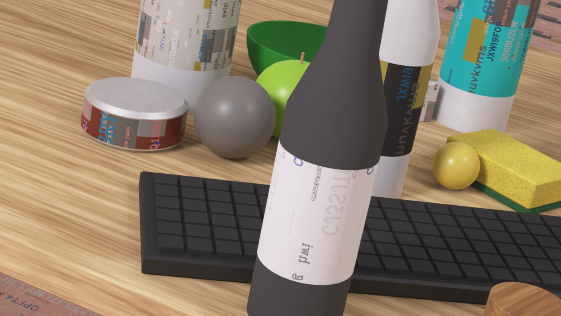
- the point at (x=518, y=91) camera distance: 121 cm
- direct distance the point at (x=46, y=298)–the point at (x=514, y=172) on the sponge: 131 cm
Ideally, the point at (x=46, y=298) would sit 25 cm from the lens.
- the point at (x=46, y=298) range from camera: 202 cm
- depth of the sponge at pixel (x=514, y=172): 90 cm
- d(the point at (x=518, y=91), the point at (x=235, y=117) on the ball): 46 cm
